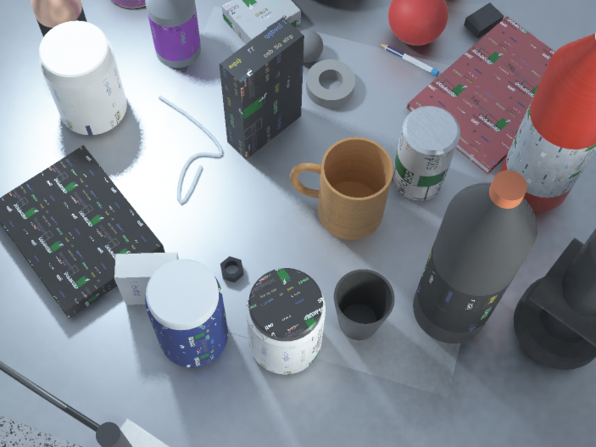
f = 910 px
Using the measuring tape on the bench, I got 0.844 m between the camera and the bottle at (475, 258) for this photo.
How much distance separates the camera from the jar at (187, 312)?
Depth: 0.914 m.
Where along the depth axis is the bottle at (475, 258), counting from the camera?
0.844 m from the camera.
